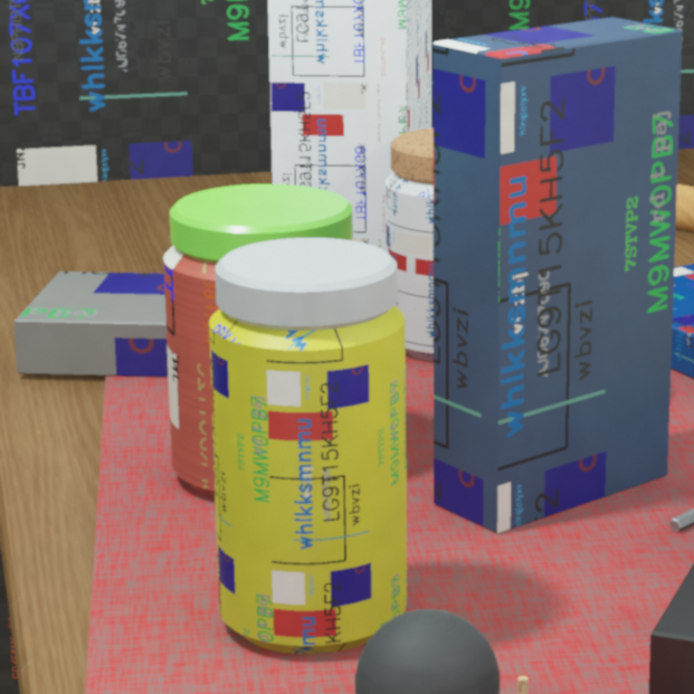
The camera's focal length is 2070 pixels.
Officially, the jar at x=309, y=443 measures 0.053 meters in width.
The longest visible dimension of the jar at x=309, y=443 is 0.117 meters.
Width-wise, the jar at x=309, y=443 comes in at 0.053 meters.
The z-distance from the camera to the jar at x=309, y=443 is 0.562 meters.
